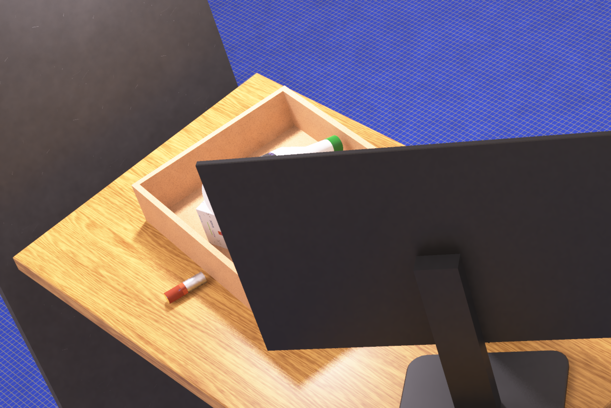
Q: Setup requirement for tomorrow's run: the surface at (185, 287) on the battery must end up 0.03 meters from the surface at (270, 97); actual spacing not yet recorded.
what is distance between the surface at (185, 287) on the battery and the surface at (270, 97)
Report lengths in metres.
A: 0.37 meters
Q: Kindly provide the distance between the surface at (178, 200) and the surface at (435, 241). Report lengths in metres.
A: 0.76 meters
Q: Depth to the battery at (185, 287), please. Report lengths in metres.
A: 2.63 meters
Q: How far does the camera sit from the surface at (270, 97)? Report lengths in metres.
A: 2.83 meters
